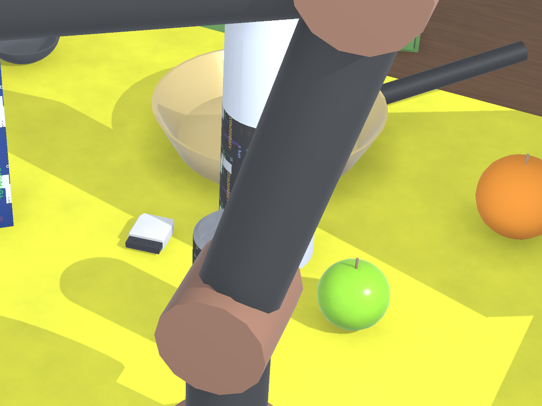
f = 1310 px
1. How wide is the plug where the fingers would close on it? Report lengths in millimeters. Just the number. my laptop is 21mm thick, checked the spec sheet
37
